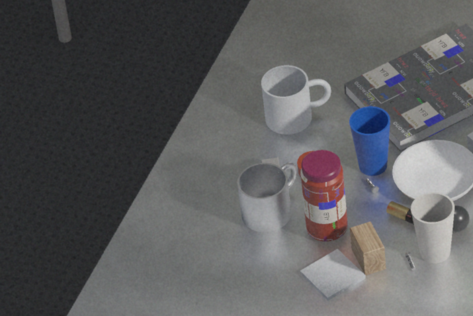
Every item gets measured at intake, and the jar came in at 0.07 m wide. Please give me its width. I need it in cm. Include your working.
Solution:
Physical size = 7.0 cm (given)
There's nothing to calculate: the width is 7.0 cm.
